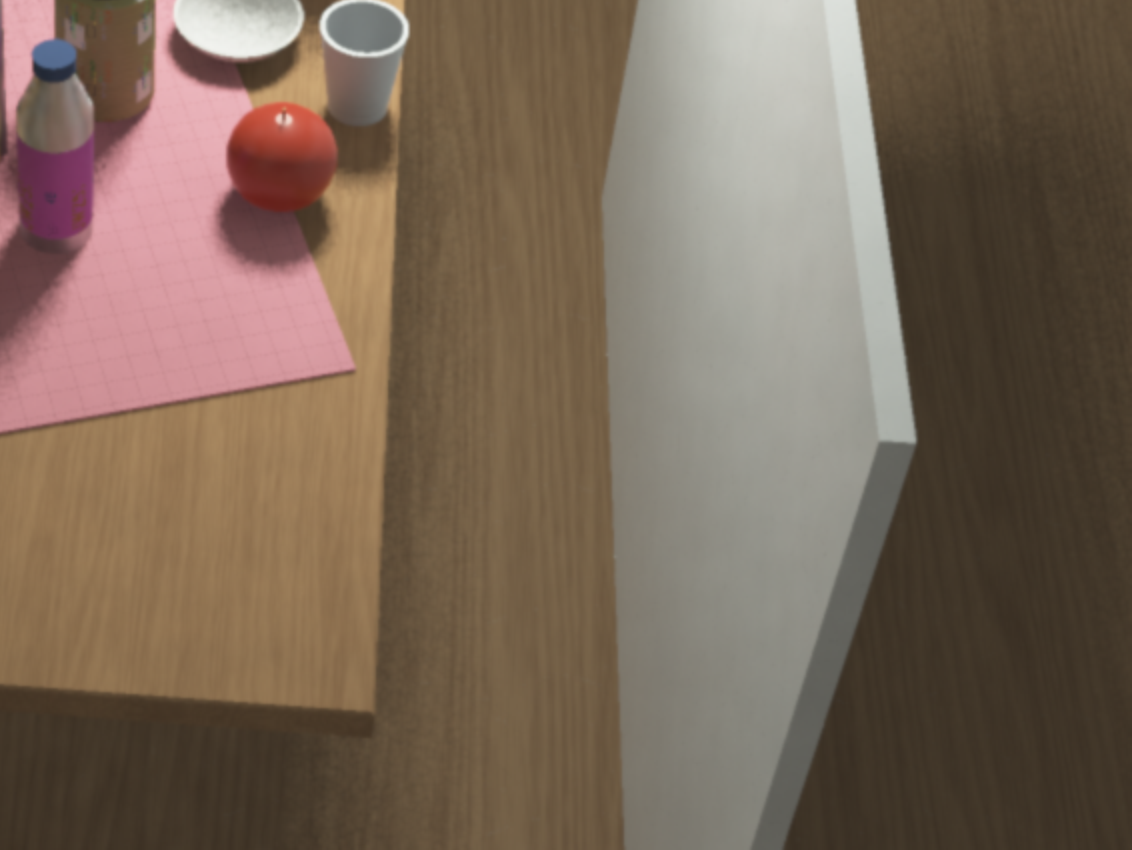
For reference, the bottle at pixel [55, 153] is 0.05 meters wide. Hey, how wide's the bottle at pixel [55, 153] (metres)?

0.05 meters.

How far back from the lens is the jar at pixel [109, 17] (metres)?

1.92 meters.

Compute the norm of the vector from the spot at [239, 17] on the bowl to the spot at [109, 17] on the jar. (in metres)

0.19 meters.

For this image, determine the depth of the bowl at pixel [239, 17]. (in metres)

2.09 meters.

